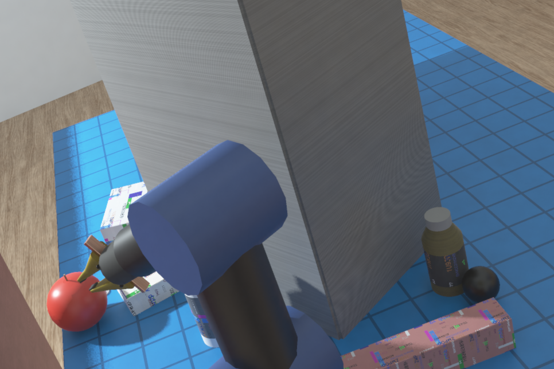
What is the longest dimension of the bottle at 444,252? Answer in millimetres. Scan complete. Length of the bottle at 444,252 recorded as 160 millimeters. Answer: 160
